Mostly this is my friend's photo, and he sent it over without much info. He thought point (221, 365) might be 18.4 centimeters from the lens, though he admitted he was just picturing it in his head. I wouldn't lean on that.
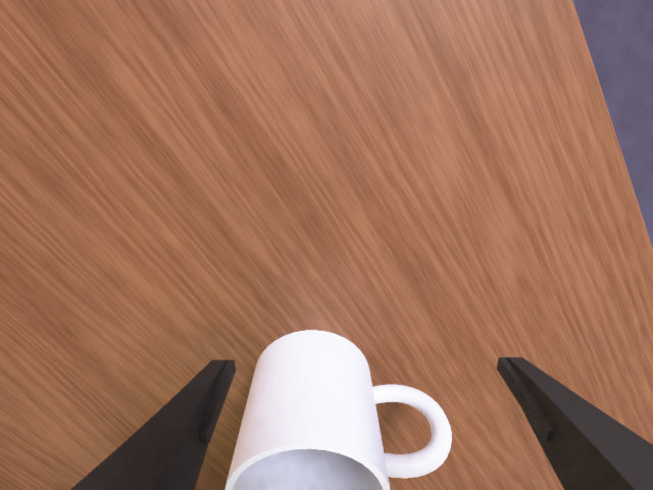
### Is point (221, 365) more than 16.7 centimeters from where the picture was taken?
No

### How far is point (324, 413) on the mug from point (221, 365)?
Approximately 7.2 centimeters

